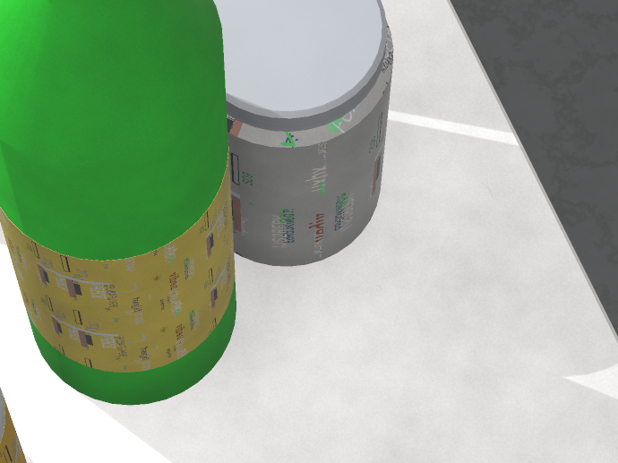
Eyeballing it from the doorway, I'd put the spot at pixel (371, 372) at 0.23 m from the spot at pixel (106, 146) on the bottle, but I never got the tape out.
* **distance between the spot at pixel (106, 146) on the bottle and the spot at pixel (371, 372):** 0.257 m
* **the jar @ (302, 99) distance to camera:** 0.8 m
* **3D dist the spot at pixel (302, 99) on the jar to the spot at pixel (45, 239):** 0.114 m
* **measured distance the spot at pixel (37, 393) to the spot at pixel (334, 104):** 0.197 m
